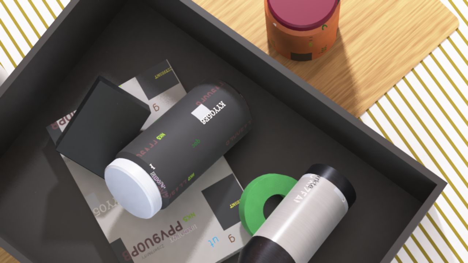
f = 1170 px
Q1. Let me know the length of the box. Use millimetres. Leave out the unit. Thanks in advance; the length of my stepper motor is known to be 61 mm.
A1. 87

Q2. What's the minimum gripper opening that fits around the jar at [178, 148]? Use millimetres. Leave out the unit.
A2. 69

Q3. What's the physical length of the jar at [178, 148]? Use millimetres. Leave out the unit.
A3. 164

